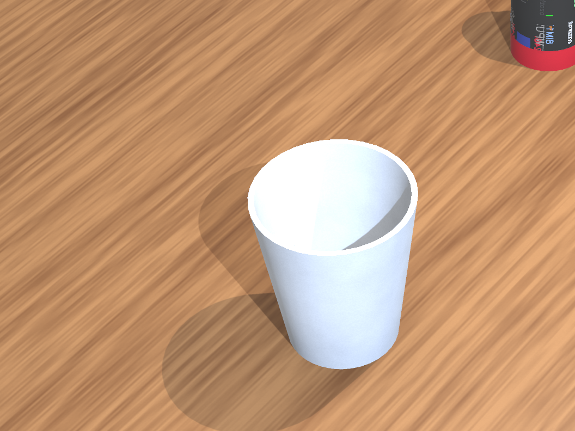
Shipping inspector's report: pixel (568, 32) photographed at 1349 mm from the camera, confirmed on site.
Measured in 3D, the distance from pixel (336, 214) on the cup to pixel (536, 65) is 279 mm.
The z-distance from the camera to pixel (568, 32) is 1349 mm.
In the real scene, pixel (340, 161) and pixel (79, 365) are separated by 226 mm, point to point.
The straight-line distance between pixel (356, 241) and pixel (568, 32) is 284 mm.
